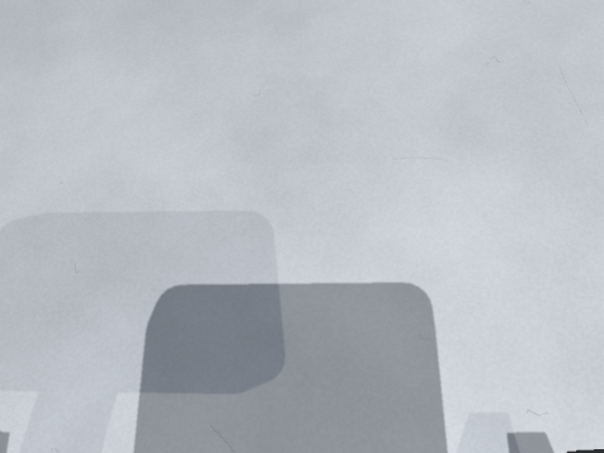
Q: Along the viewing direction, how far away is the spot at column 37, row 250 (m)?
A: Approx. 0.142 m.
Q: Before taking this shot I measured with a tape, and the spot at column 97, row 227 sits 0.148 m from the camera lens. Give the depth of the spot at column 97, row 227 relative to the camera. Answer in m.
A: 0.148 m.
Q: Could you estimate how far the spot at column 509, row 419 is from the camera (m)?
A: Approx. 0.117 m.
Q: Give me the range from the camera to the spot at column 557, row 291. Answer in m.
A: Approx. 0.129 m.
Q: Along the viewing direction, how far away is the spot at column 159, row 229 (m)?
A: Approx. 0.146 m.
